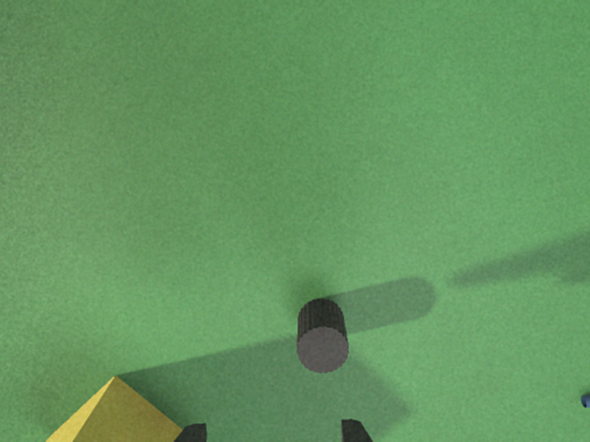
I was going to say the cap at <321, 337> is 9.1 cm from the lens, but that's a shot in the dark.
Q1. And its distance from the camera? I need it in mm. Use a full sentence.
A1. The camera sees the cap at <321, 337> at a depth of 144 millimeters.

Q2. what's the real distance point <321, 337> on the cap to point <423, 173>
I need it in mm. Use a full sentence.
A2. The direct distance between point <321, 337> on the cap and point <423, 173> works out to 59 millimeters.

